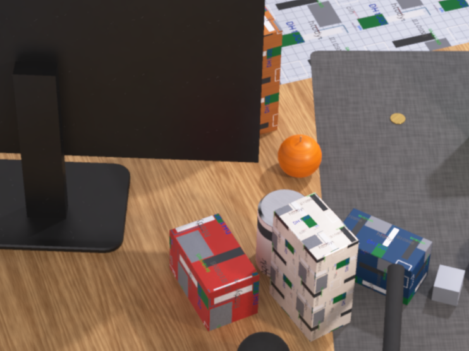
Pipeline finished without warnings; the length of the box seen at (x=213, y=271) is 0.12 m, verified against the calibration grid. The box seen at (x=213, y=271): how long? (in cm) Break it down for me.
True size = 12.0 cm (as stated)
There's nothing to calculate: the length is 12.0 cm.
